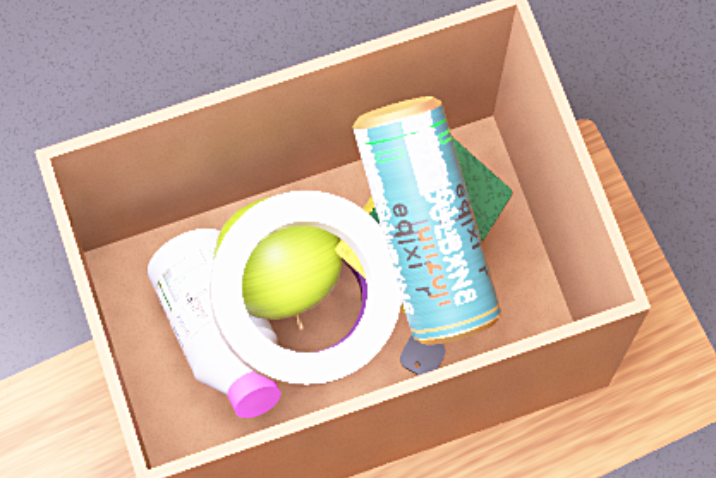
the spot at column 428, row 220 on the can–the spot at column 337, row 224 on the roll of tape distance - 0.07 m
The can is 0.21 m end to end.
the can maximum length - 0.21 m
